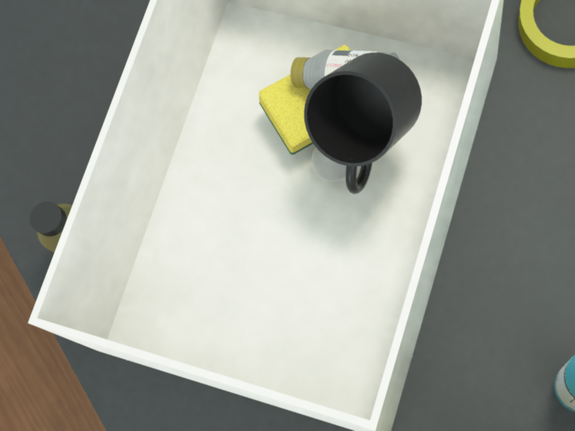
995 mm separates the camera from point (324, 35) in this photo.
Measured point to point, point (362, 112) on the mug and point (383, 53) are 57 mm apart.
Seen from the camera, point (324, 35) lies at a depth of 995 mm.
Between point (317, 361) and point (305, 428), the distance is 62 mm.
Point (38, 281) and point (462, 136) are 448 mm apart.
